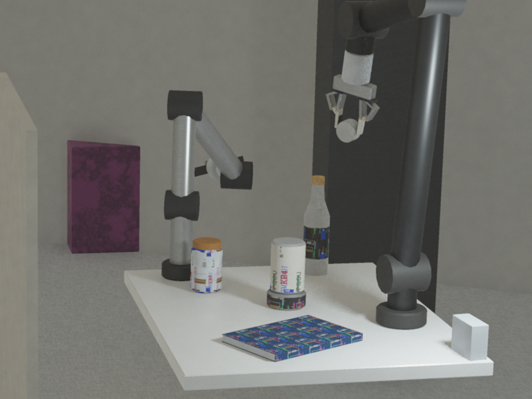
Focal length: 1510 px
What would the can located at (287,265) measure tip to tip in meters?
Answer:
0.12
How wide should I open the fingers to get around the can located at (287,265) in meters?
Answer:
0.07
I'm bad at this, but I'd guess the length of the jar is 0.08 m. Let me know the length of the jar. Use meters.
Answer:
0.12
